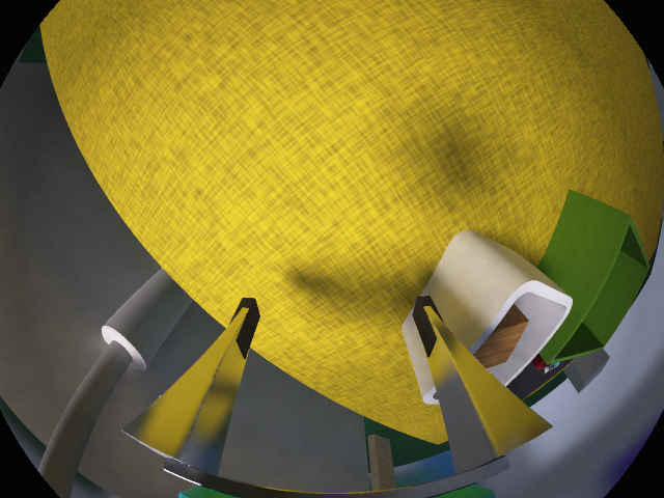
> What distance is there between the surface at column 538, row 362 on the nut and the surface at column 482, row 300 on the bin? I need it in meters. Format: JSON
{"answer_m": 0.322}
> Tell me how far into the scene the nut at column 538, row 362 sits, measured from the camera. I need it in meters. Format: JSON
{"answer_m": 0.232}
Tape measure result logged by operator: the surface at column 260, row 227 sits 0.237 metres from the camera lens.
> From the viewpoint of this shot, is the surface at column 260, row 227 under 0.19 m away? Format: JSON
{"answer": false}
